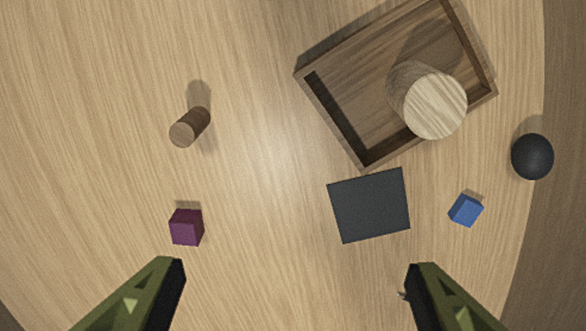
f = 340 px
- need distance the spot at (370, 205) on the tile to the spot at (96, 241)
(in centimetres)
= 41
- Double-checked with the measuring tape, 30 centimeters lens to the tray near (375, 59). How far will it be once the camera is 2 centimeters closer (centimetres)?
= 28
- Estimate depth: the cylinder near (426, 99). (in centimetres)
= 24
